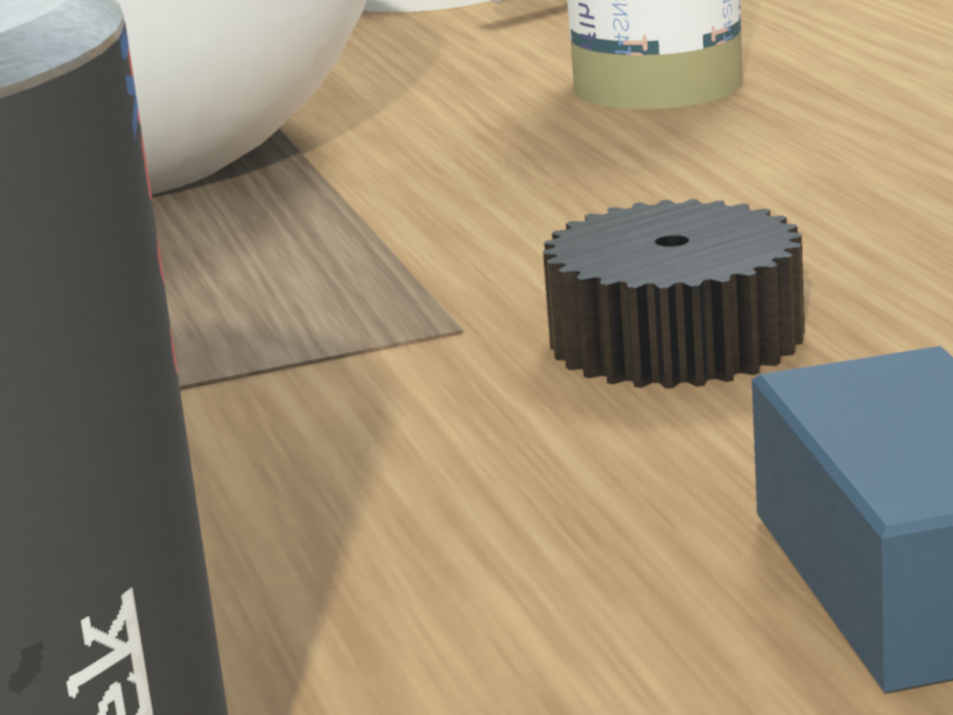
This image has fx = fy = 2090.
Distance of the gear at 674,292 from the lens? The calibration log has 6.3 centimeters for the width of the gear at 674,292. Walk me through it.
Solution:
True size = 6.3 cm, as given
Edge pixels: (546, 298), (803, 289)
Apparent size = √((803 - 546)² + (298 - 289)²) = 257 px
Distance = focal length · true size / apparent size = 2090 · 6.3 / 257 = 51.2 cm
